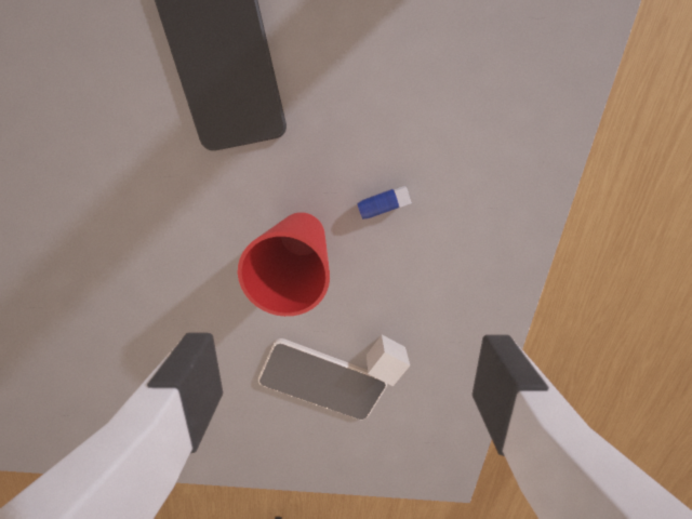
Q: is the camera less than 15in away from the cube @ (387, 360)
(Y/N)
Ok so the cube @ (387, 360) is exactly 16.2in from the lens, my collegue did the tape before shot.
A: N
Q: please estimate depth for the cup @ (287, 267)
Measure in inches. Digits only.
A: 14.3
